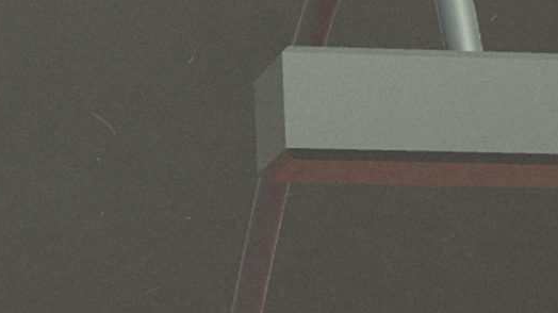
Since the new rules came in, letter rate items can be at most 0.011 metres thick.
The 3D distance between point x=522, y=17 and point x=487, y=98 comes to 0.633 metres.
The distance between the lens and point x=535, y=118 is 0.762 metres.
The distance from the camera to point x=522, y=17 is 1.39 metres.
